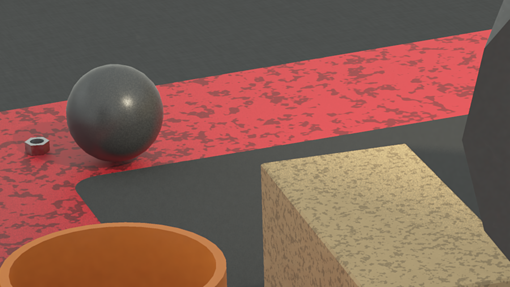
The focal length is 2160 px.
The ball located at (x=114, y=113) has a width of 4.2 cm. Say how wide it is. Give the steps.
Actual span = 4.2 cm (given)
There's nothing to calculate: the width is 4.2 cm.
